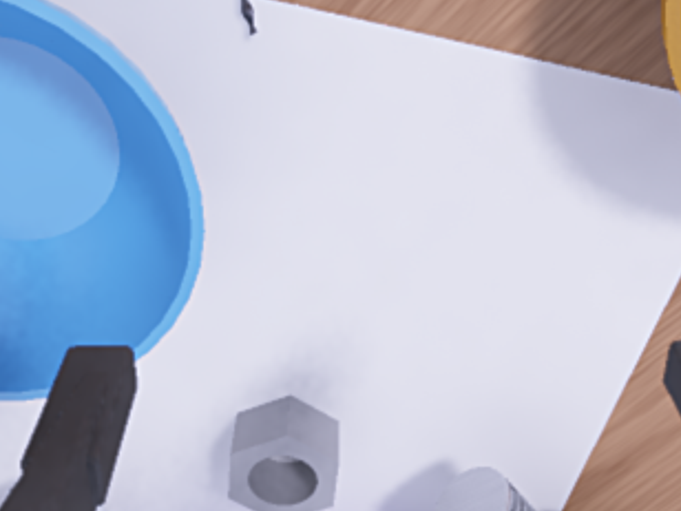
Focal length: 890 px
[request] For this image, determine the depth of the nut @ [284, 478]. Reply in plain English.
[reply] Roughly 289 millimetres.
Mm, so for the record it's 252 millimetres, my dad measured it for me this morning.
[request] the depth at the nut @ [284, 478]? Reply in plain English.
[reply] Depth: 252 millimetres.
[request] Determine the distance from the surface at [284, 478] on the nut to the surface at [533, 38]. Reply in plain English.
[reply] Straight line: 137 millimetres.
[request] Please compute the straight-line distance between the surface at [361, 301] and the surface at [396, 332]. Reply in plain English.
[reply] I get 13 millimetres.
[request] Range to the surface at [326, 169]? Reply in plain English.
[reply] The depth is 204 millimetres.
